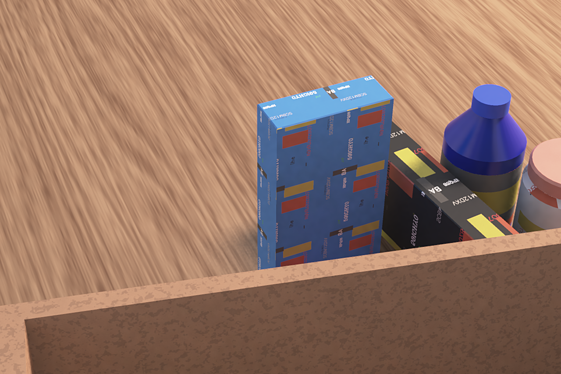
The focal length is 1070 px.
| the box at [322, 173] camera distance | 79.9cm |
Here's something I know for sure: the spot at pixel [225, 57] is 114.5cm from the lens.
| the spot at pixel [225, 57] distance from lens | 114.5cm |
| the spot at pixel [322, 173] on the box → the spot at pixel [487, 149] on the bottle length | 14.3cm |
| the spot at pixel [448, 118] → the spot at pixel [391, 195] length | 20.6cm |
